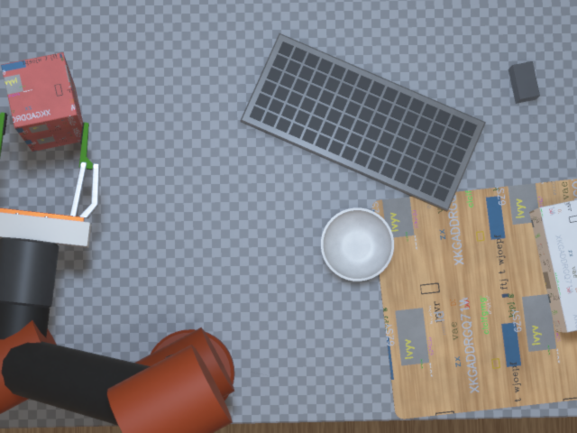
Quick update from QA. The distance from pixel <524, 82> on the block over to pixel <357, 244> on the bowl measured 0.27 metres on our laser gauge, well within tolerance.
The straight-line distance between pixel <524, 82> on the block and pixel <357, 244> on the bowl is 0.27 metres.
